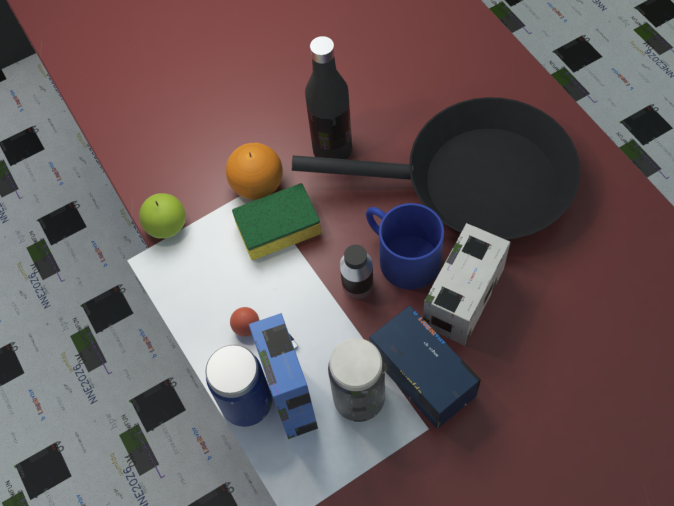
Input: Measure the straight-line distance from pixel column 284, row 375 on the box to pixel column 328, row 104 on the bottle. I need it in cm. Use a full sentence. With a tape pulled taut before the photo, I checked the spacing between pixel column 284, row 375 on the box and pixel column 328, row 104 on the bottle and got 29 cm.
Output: Pixel column 284, row 375 on the box and pixel column 328, row 104 on the bottle are 29 centimeters apart.
